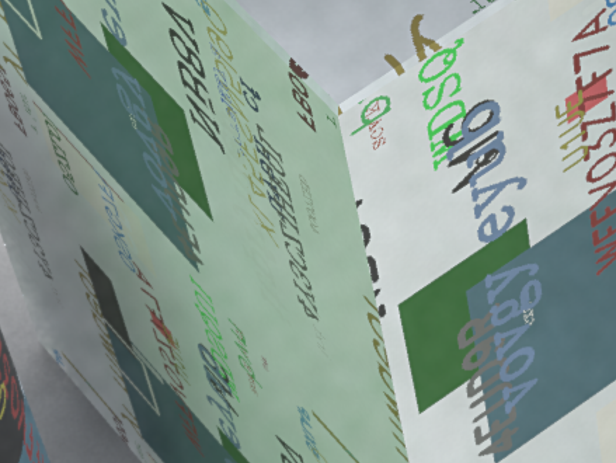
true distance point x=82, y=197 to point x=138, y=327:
1.2in
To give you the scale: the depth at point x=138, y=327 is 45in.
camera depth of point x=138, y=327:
45in
